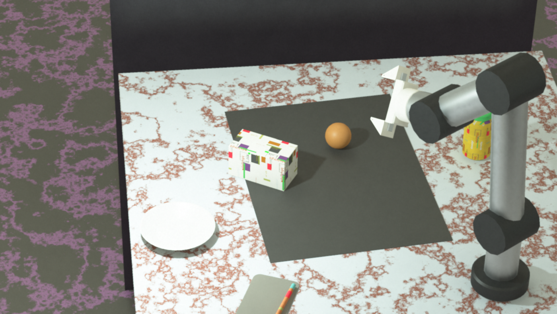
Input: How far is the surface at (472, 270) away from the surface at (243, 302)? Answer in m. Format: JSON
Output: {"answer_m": 0.5}
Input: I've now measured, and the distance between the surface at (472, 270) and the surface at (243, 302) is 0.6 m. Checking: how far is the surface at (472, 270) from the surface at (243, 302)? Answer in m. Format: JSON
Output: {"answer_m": 0.6}
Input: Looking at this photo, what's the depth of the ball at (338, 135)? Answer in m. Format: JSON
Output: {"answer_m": 4.3}
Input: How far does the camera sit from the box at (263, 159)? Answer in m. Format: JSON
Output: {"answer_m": 4.2}
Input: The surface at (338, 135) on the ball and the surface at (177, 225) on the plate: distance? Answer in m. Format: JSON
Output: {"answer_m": 0.5}
